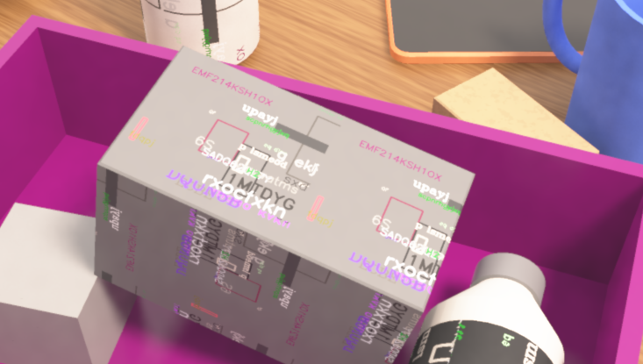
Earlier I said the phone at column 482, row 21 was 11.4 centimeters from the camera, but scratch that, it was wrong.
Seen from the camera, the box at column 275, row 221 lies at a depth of 32.3 centimeters.
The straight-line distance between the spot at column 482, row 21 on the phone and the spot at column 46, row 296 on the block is 31.1 centimeters.
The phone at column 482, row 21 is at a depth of 56.5 centimeters.
